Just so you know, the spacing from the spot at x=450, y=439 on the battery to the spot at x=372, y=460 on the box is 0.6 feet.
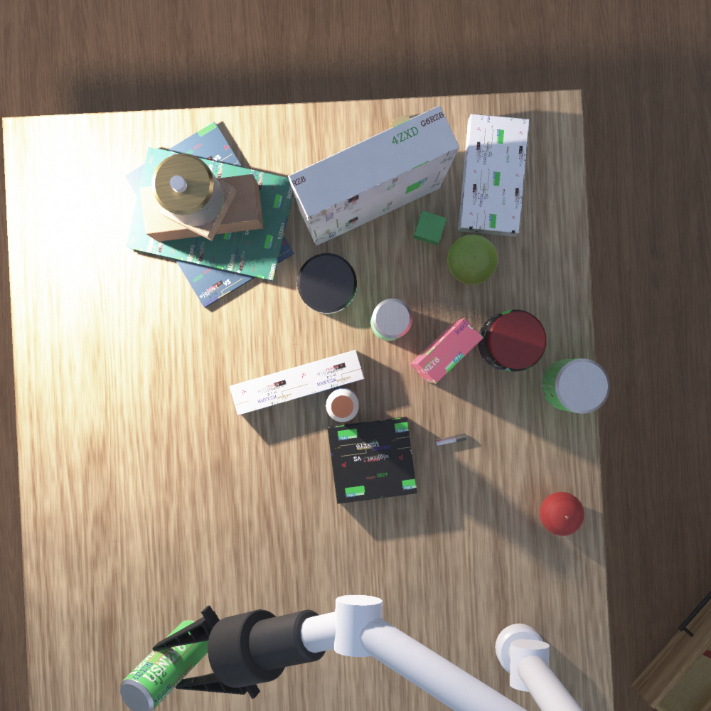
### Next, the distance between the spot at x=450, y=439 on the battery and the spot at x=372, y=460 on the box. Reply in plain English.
Based on your figure, 0.6 feet.

